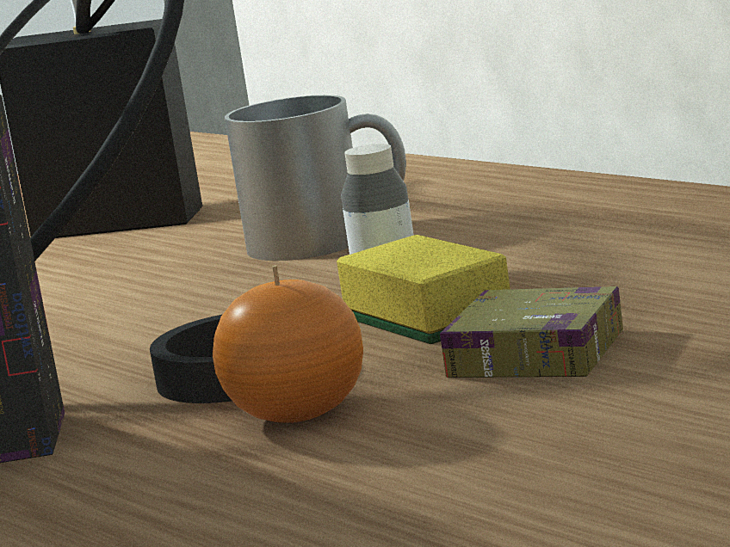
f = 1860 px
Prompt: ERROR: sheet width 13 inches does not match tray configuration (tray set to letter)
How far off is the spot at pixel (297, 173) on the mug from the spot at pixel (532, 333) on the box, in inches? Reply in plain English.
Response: Between the spot at pixel (532, 333) on the box and the spot at pixel (297, 173) on the mug, the distance is 14 inches.

